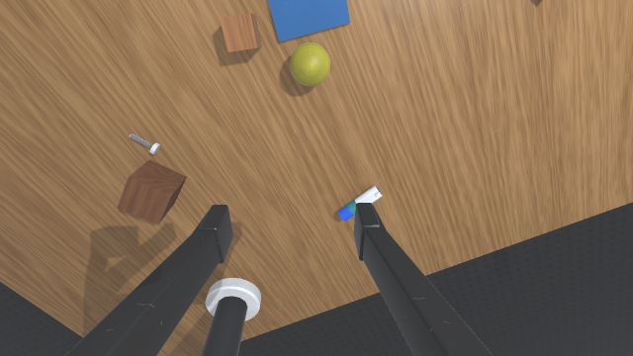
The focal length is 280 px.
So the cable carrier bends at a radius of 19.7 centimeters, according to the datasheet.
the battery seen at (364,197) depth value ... 38.2 centimeters.
